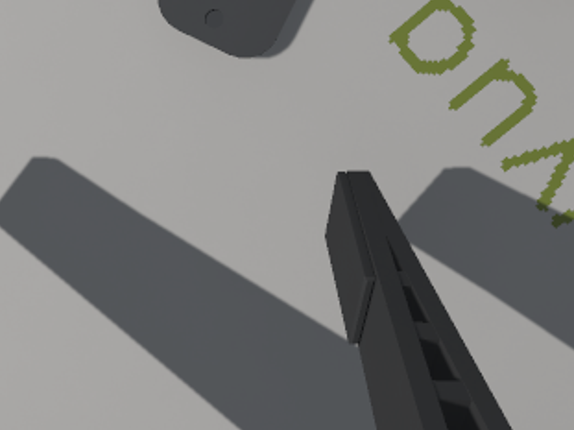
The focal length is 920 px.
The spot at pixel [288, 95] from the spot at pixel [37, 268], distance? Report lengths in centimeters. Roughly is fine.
The spot at pixel [288, 95] and the spot at pixel [37, 268] are 7 centimetres apart.

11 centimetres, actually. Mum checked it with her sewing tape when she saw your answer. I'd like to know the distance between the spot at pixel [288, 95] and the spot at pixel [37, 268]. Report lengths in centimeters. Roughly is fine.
Taking depth into account, the spot at pixel [288, 95] and the spot at pixel [37, 268] are 11 centimetres apart.

